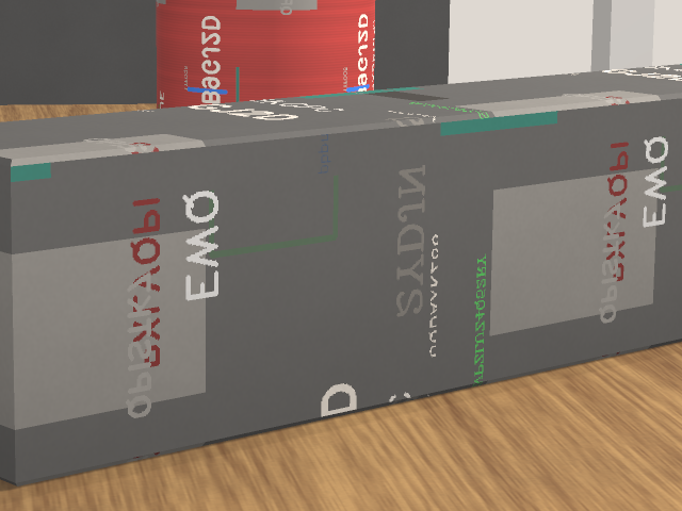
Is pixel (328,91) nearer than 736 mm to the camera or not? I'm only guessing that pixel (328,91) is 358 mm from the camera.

Yes.

